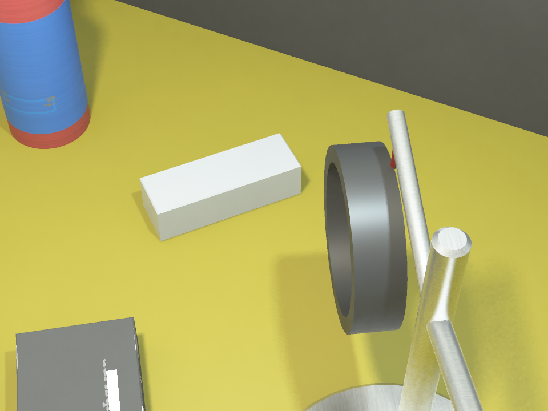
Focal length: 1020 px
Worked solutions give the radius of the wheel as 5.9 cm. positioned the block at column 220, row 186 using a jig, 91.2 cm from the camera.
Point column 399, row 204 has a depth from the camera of 63.7 cm.
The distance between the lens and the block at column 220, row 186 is 91.2 cm.
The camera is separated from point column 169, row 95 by 104.7 cm.
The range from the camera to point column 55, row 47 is 91.4 cm.
